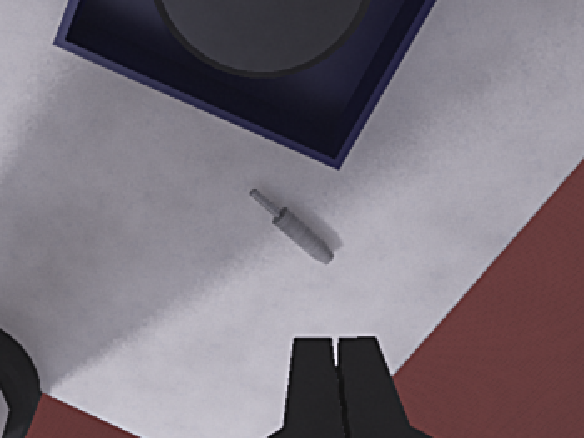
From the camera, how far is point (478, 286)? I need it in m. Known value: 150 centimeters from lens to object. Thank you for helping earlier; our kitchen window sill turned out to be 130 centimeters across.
1.5
